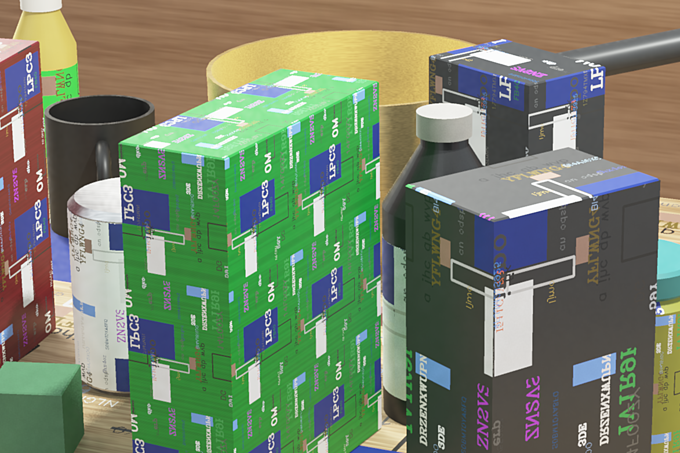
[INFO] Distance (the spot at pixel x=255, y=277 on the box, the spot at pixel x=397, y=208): 0.141 metres
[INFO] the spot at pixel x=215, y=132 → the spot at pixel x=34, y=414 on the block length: 0.201 metres
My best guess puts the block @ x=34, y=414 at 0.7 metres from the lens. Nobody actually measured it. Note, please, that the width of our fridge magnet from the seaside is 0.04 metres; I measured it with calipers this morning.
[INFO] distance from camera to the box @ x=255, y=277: 1.079 metres
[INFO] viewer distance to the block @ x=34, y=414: 1.176 metres
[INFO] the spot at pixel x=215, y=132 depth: 1.078 metres
